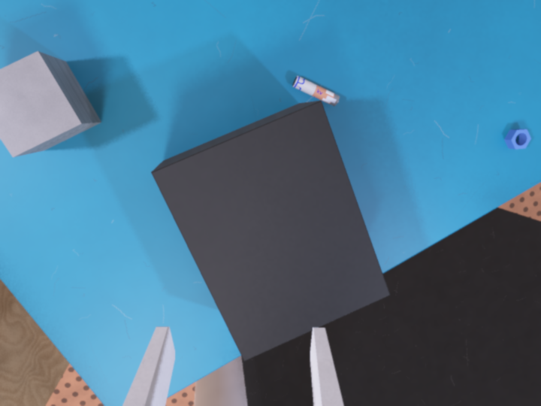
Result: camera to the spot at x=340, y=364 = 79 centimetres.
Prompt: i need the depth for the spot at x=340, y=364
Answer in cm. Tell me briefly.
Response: The answer is 79 centimetres.

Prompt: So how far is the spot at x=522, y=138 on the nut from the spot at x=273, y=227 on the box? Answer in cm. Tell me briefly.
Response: Straight line: 29 centimetres.

